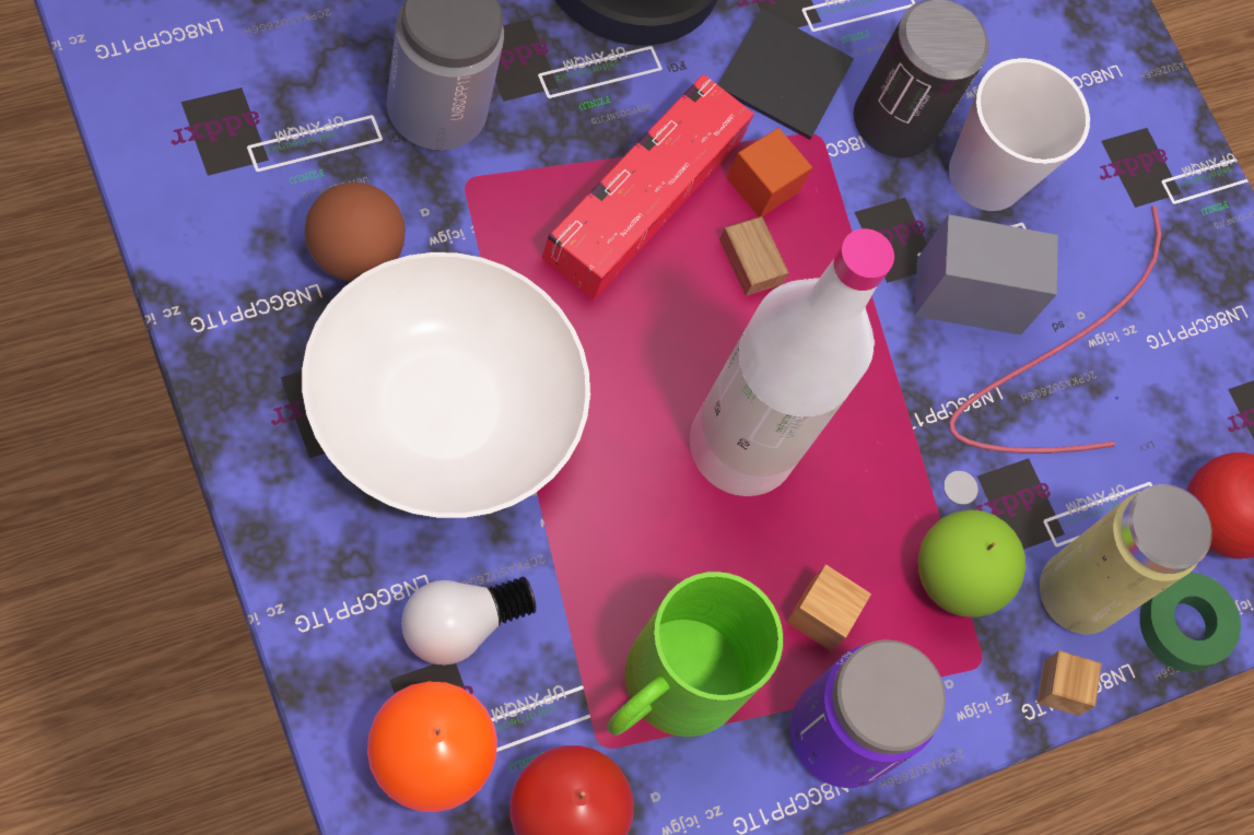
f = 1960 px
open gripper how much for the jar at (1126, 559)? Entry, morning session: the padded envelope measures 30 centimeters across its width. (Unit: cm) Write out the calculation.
Distance from the camera: about 125.1 cm
Edges: (1099, 520), (1150, 597)
Size in pixels = sqrt((1150 - 1099)^2 + (597 - 520)^2) = 92 px
Physical size = distance from the camera * size in pixels / focal length = 125.1 * 92 / 1960 = 5.9 cm
